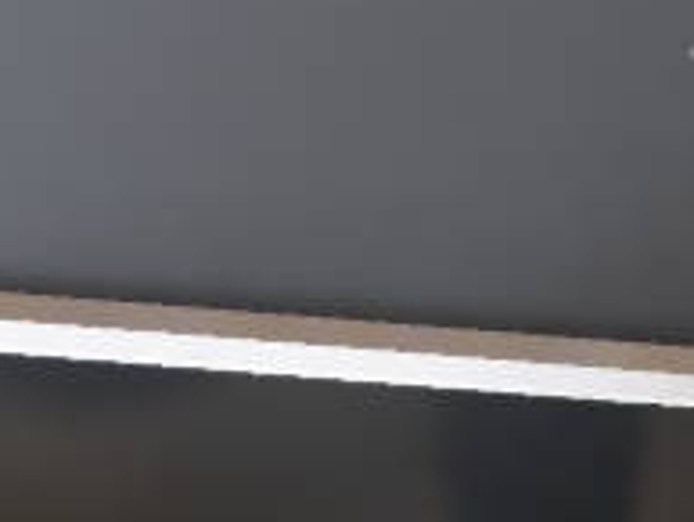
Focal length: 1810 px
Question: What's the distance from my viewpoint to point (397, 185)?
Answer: 14.9 cm.

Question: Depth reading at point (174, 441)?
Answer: 14.7 cm.

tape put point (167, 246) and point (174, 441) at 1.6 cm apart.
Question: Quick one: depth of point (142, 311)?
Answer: 14.9 cm.

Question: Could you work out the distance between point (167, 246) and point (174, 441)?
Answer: 1.6 cm.

